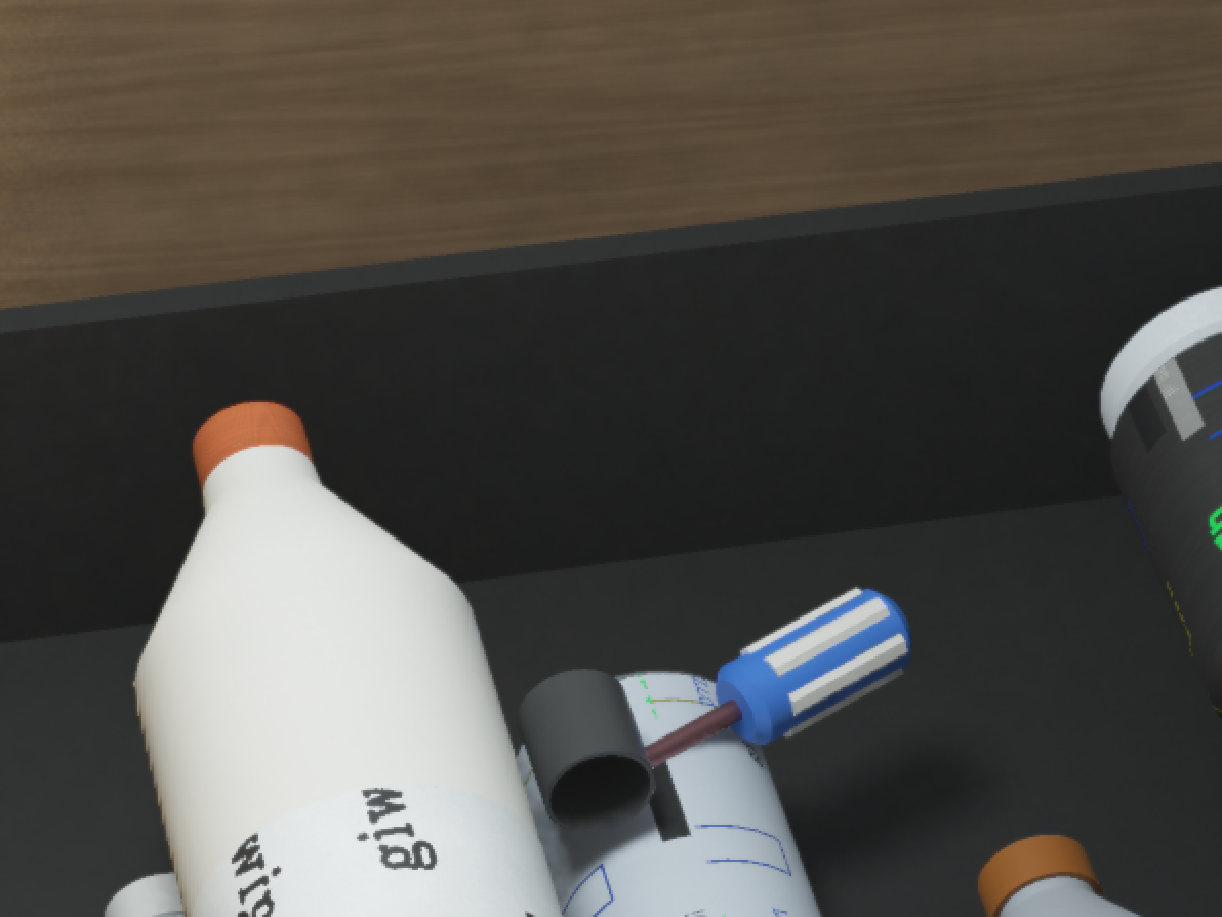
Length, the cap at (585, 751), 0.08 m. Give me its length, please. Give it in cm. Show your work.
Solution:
True size ≈ 8.0 cm, as given
Answer: 8.0 cm
